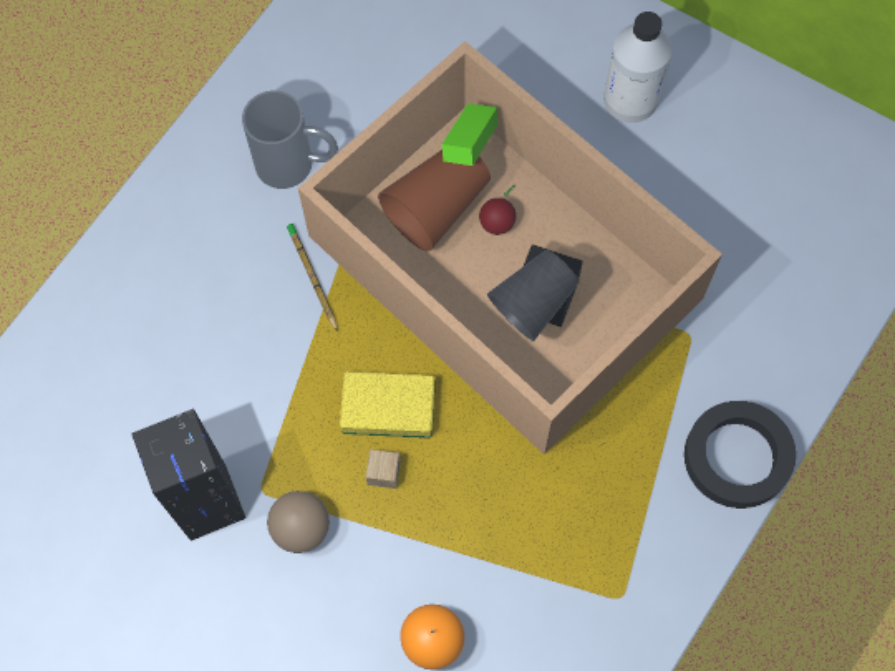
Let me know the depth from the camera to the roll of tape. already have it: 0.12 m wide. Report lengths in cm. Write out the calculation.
Physical size = 12.0 cm (your figure)
Edge pixels: (685, 454), (794, 454)
Size in pixels = 794 - 685 = 109 px
Focal length ≈ 1360 px
Distance from the camera = focal length × physical size / size in pixels = 1360 × 12.0 / 109 = 149.7 cm
